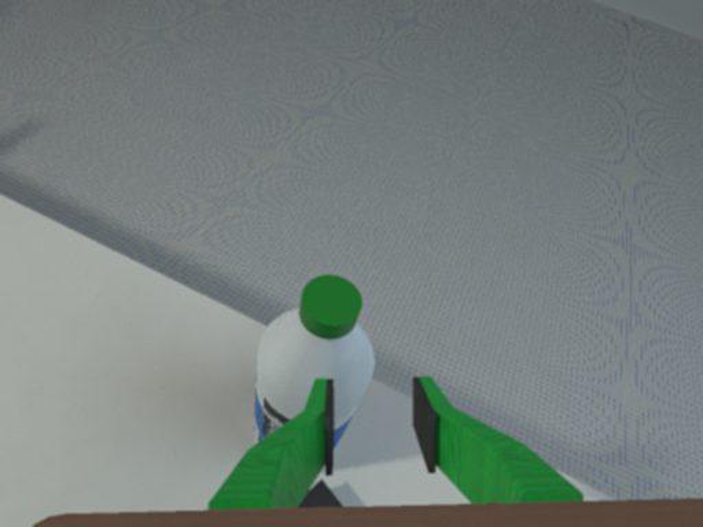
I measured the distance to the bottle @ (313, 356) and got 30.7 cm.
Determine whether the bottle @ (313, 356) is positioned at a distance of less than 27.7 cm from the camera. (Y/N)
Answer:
N.
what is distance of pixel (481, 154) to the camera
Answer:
258.7 cm.
